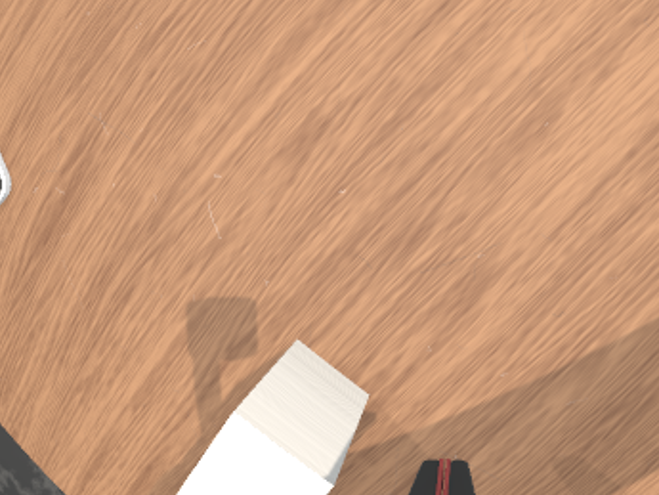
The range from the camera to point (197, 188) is 288 millimeters.
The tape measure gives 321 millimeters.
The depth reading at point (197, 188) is 321 millimeters.
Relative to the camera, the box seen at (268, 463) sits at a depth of 226 millimeters.
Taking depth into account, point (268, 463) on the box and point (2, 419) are 316 millimeters apart.
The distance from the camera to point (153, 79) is 318 millimeters.
